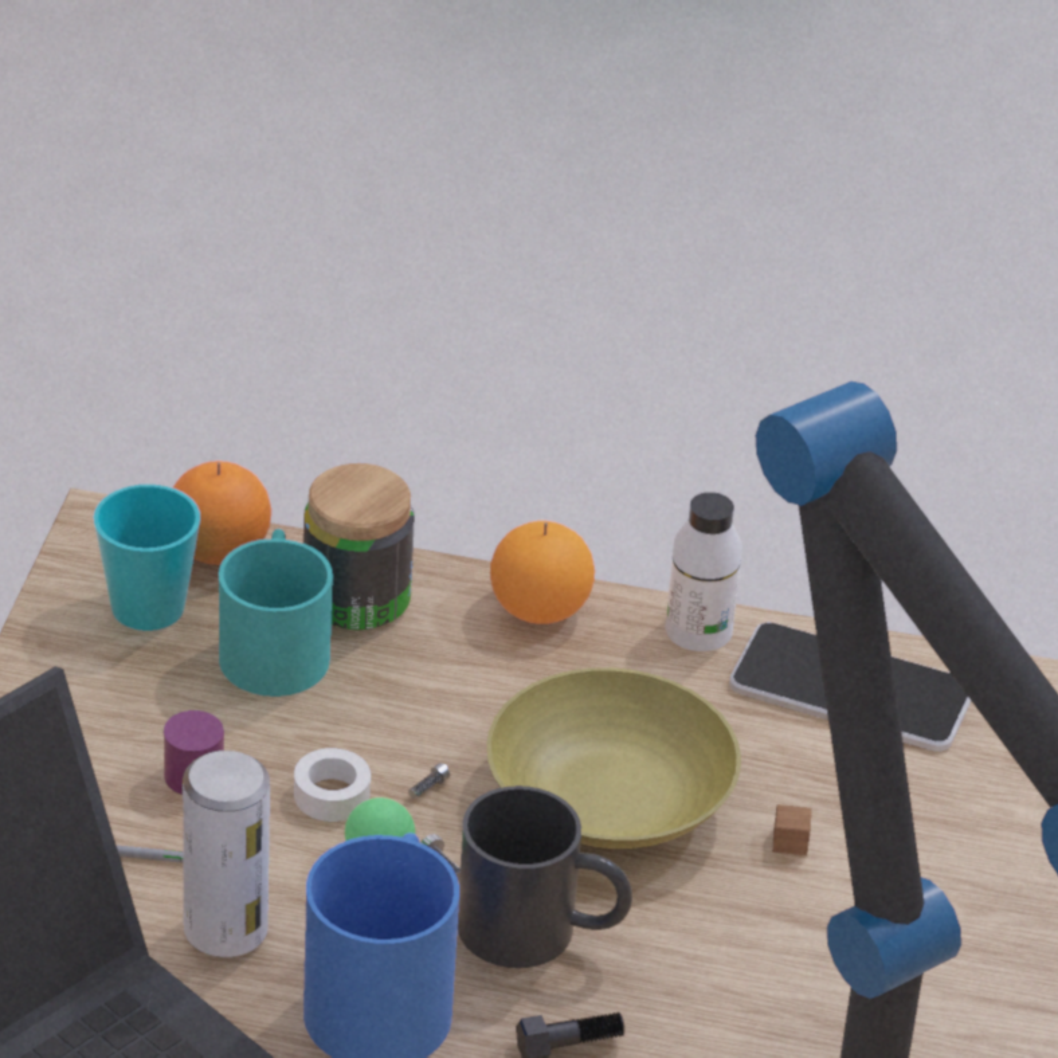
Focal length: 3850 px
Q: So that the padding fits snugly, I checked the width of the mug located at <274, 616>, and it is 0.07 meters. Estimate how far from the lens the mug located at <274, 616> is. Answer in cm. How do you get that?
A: Real size ~ 7.0 cm (your figure)
Endpoints: (219, 612), (330, 612)
Size in the image = 330 - 219 = 111 px
Distance from the camera = focal length * real size / size in the image = 3850 * 7.0 / 111 = 242.8 cm
